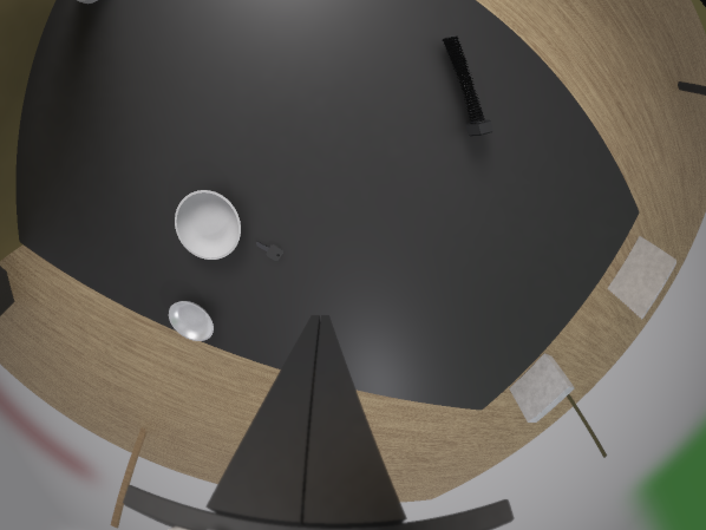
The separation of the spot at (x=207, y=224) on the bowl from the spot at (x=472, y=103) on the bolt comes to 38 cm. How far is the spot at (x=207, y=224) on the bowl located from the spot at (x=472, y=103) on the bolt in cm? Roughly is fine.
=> 38 cm
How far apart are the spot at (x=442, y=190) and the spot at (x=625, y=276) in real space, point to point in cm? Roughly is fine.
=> around 267 cm
